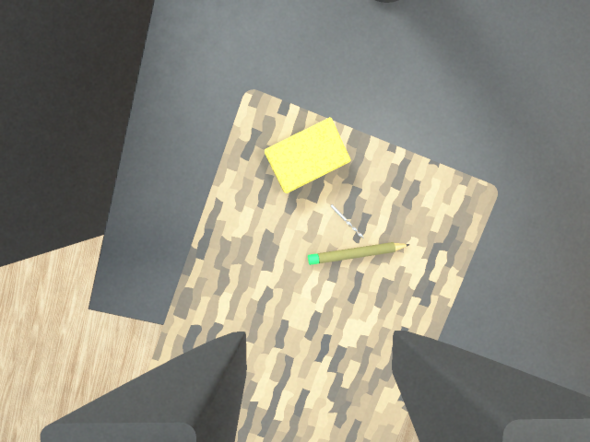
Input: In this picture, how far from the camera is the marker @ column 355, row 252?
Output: 44.6 cm
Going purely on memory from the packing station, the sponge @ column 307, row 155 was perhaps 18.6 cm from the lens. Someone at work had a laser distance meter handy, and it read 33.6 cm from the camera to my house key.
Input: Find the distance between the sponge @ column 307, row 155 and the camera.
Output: 40.6 cm
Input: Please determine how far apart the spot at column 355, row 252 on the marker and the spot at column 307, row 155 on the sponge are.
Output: 14.4 cm
